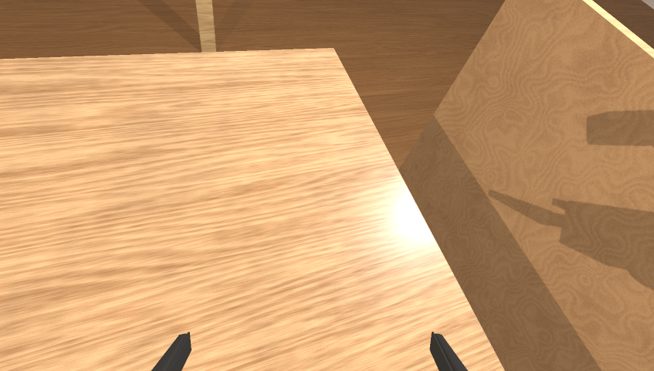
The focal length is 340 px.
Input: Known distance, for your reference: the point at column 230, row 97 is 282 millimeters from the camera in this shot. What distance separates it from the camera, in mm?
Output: 282 millimeters
